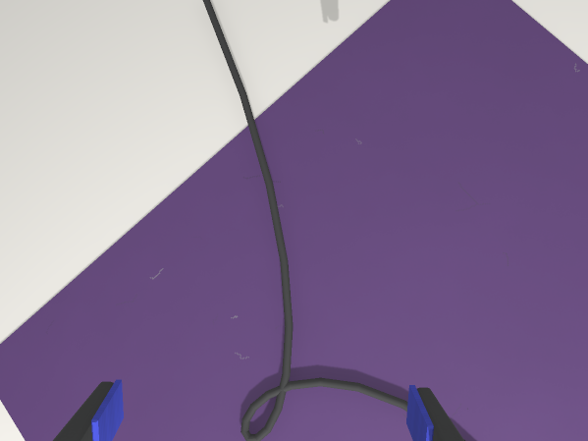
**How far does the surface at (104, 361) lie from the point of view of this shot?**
around 10.8 inches

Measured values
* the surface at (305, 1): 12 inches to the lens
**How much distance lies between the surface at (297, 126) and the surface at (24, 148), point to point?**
around 6.7 inches

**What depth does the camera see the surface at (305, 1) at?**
12 inches

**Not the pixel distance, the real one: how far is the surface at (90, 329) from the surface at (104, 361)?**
around 0.8 inches

